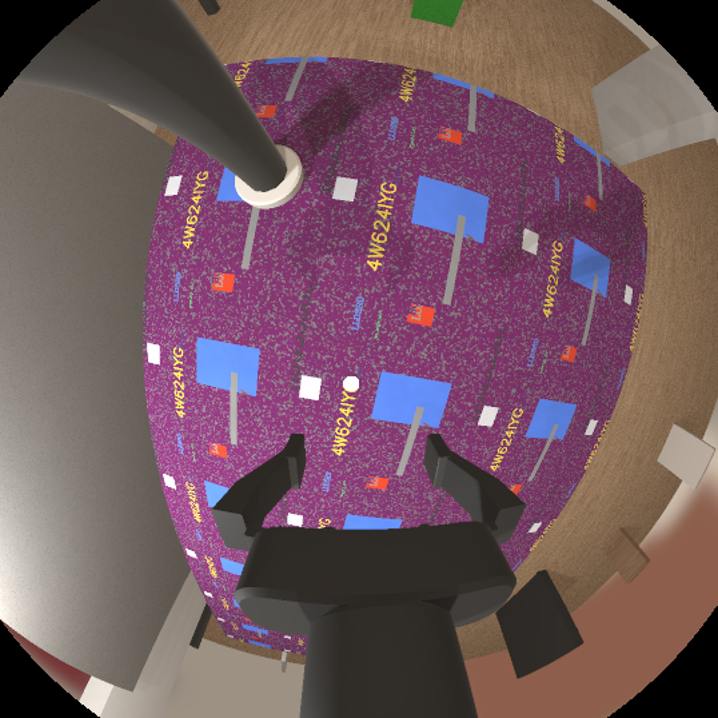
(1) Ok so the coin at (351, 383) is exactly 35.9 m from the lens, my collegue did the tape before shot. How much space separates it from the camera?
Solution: It looks closer to 35.9cm, so I'd double-check that 35.9 m.
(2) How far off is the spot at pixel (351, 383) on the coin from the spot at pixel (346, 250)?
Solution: Approximately 17.1cm.
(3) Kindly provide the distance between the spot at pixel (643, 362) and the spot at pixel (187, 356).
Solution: Approximately 205.4cm.
